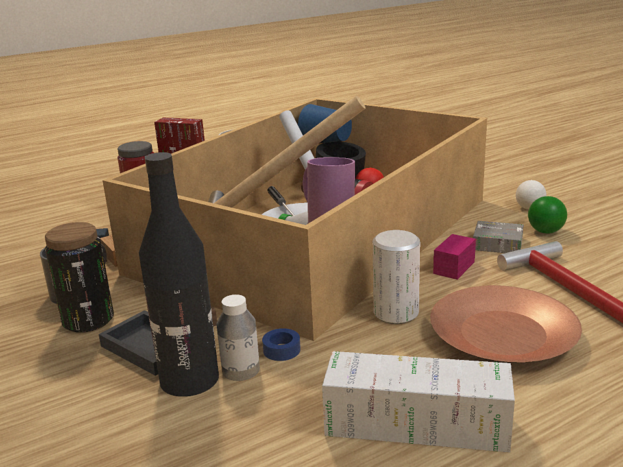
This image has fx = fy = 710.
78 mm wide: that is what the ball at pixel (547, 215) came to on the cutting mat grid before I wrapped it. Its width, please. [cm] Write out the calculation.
Actual span ≈ 7.8 cm (given)
Answer: 7.8 cm
